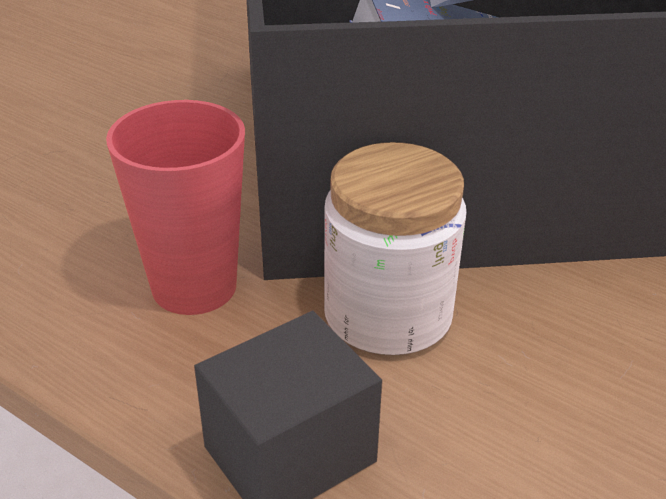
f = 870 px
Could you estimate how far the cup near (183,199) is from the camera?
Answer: 0.468 metres.
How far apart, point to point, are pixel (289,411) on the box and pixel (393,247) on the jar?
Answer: 0.108 metres.
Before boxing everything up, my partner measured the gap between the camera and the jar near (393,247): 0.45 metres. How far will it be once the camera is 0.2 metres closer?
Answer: 0.25 metres.
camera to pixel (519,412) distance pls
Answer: 0.472 metres.
